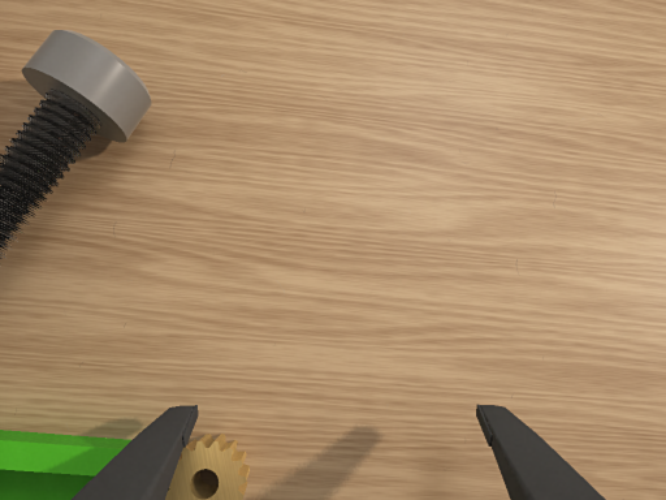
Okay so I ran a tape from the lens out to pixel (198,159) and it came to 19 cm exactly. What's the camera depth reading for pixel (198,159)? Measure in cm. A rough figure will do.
19 cm
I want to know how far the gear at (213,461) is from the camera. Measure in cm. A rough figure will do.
15 cm
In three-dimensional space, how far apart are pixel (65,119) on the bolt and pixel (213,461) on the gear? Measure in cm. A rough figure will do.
12 cm
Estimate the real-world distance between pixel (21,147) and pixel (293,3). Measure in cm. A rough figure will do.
12 cm
